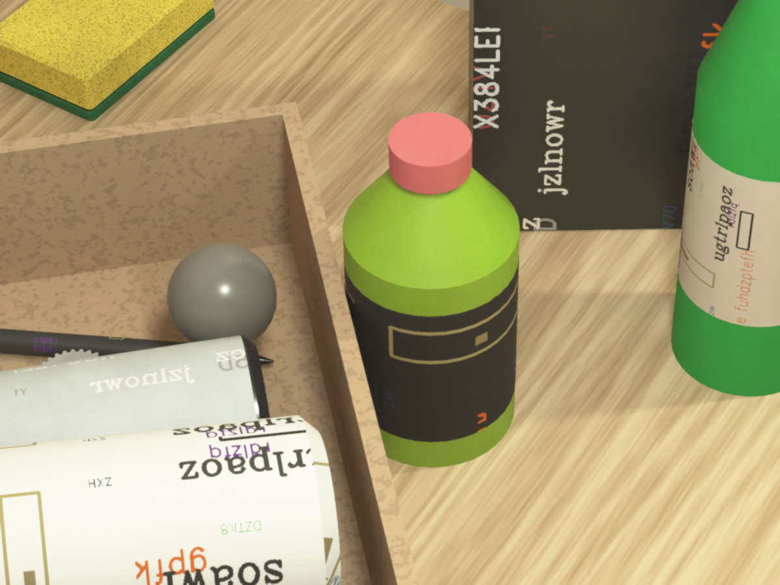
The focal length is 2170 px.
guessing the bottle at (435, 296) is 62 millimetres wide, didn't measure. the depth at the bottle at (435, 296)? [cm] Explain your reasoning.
Actual span ~ 6.4 cm
Endpoints: (345, 289), (517, 289)
Span in pixels = 517 - 345 = 172 px
Distance from the camera = focal length * actual span / span in pixels = 2170 * 6.4 / 172 = 80.7 cm
